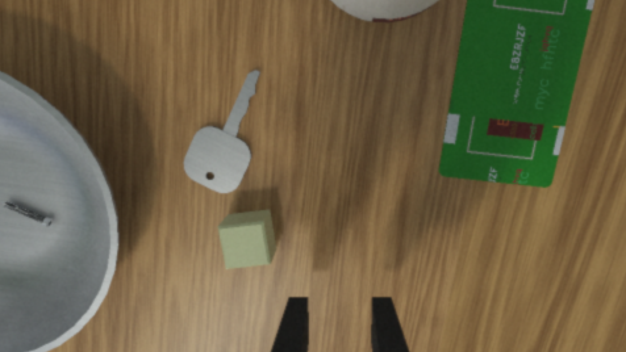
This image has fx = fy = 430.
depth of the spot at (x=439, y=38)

about 18.9 cm

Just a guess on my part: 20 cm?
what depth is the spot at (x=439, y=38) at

about 18.9 cm

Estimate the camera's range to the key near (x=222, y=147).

about 20.1 cm

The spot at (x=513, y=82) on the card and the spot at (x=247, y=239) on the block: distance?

about 13.7 cm

